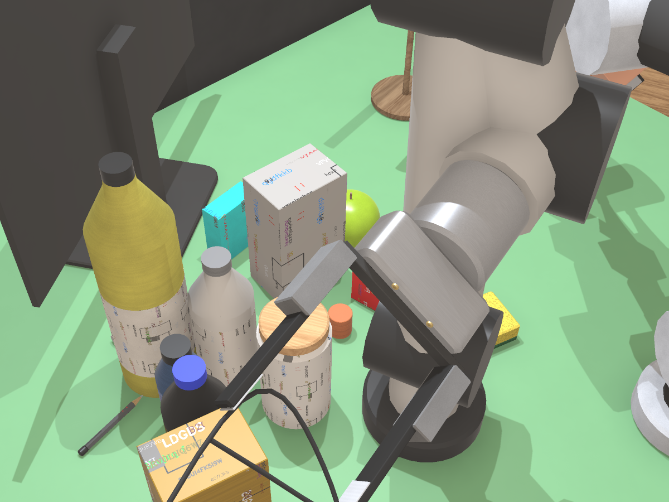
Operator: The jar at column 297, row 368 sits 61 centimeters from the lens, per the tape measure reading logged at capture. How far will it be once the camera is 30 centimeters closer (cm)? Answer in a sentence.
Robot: Going by the figure you gave, it's 31 centimeters.
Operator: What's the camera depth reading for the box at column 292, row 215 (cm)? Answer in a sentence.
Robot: The depth is 69 centimeters.
